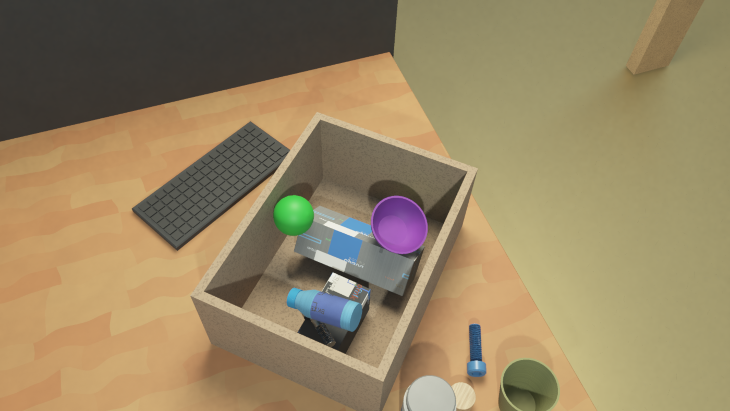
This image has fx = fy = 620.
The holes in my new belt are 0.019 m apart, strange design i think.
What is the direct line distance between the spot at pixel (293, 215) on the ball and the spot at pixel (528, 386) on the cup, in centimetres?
roughly 45.8 centimetres
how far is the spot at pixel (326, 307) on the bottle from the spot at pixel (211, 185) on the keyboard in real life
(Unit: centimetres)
roughly 42.2 centimetres
